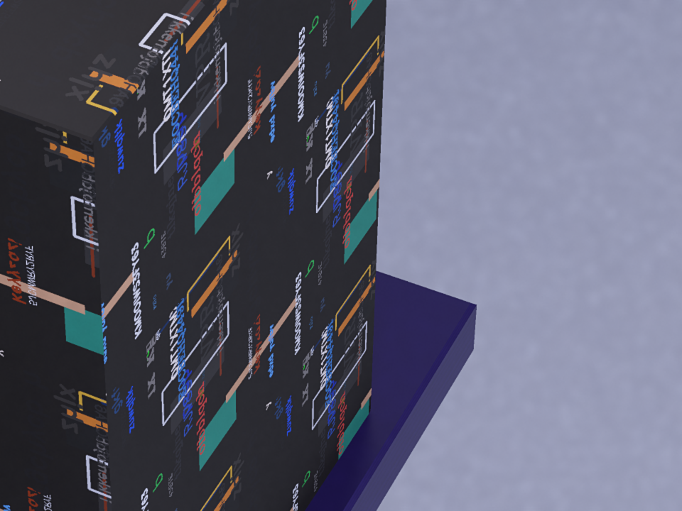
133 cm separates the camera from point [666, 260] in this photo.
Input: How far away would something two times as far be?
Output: 266 cm
